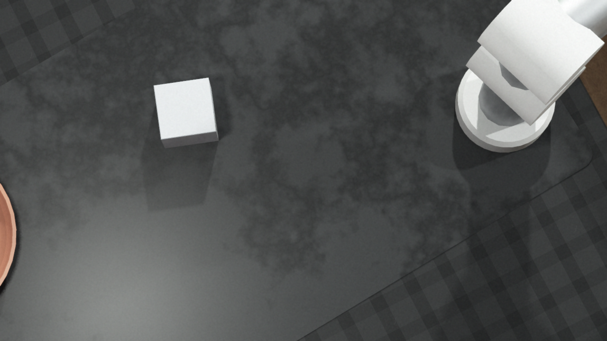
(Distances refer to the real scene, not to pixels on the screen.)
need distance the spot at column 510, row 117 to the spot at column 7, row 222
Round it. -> 0.4 m
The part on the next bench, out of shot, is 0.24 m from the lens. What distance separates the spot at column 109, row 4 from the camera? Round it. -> 1.6 m
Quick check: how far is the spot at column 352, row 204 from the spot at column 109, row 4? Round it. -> 0.3 m
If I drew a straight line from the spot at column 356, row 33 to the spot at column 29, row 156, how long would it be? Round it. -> 0.3 m
